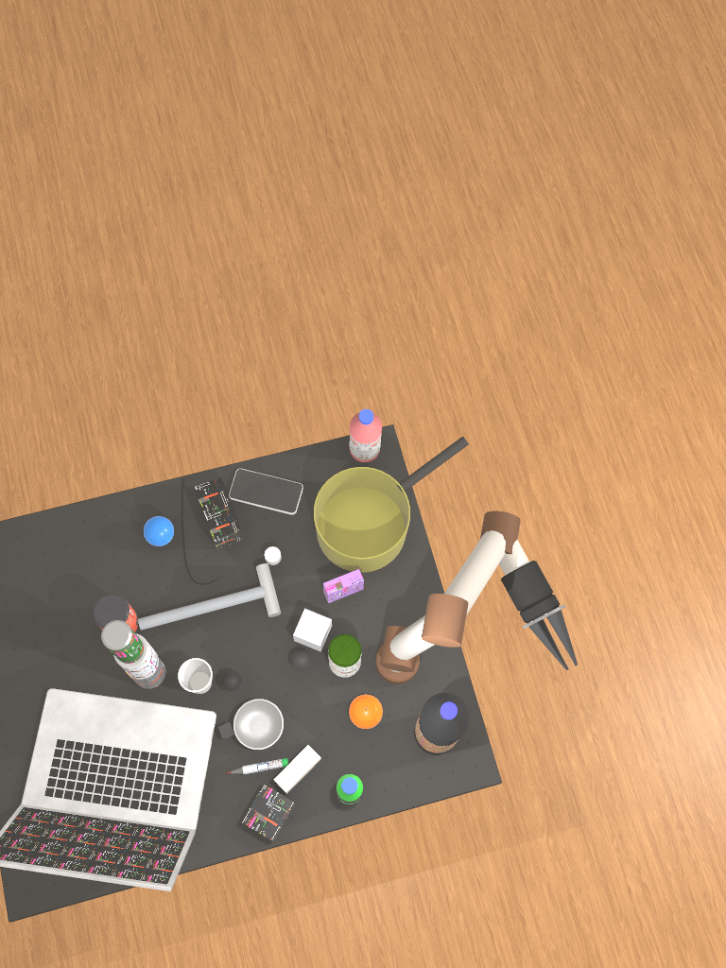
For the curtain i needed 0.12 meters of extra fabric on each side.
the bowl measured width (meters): 0.1
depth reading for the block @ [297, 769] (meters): 2.23
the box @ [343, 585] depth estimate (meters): 2.31
